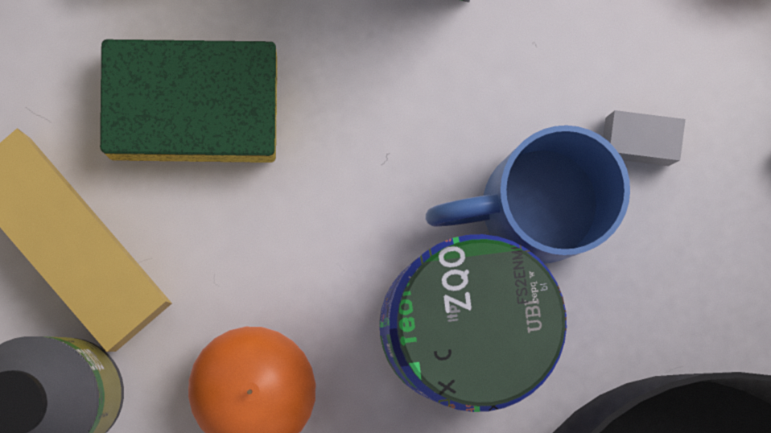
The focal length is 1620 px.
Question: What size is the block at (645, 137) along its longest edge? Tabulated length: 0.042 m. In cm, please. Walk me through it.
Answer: True span = 4.2 cm (as stated)
There's nothing to calculate: the length is 4.2 cm.
